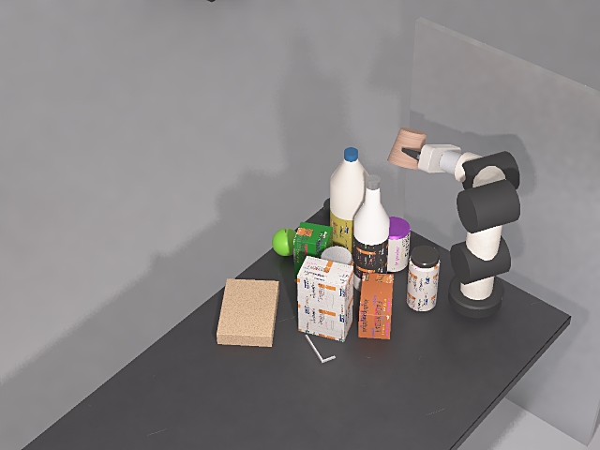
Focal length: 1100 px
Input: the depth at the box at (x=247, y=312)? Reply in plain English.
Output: Estimated at 2.36 m.
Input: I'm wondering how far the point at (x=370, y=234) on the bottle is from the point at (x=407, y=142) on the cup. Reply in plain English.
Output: I'd say 0.29 m.
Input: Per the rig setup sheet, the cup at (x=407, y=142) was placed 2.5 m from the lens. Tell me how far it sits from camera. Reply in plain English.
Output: 2.5 m from the camera.
